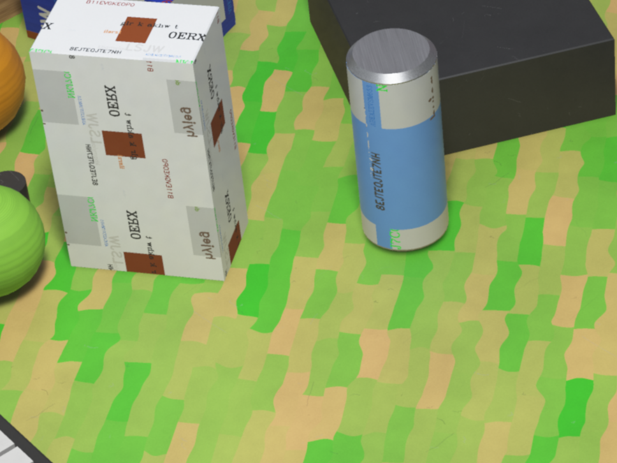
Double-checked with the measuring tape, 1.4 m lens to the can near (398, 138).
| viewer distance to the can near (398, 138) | 1.4 m. |
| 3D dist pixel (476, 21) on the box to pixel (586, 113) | 0.1 m. |
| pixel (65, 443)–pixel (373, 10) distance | 0.4 m. |
